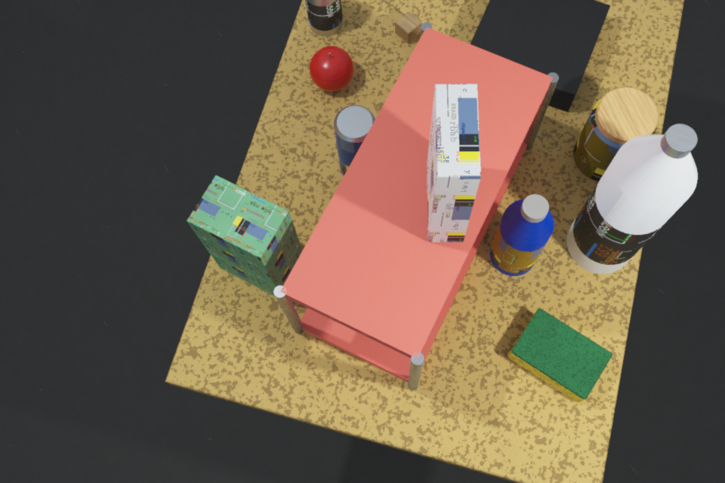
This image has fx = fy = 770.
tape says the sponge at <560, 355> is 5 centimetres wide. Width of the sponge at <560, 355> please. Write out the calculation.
Actual size = 5.0 cm (as stated)
There's nothing to calculate: the width is 5.0 cm.
